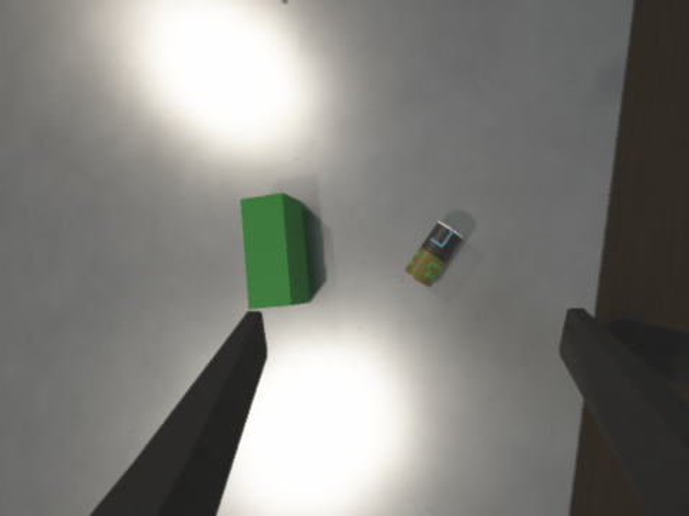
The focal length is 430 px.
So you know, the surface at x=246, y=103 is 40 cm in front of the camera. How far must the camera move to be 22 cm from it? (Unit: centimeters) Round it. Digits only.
18
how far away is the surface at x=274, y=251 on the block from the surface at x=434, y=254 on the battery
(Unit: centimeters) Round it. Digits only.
12
